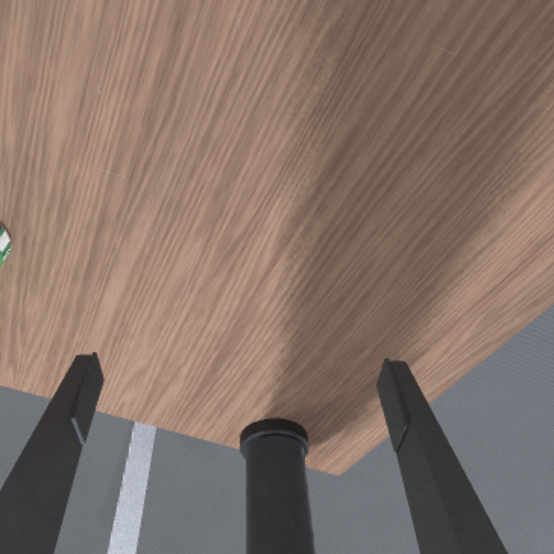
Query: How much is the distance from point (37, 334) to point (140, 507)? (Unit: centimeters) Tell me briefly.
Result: Roughly 136.1 centimetres in a straight line.
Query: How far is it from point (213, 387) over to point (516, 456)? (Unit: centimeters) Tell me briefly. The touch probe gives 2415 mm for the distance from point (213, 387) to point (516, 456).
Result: 241.5 centimetres
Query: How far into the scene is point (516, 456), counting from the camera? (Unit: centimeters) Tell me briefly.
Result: Depth: 241 centimetres.
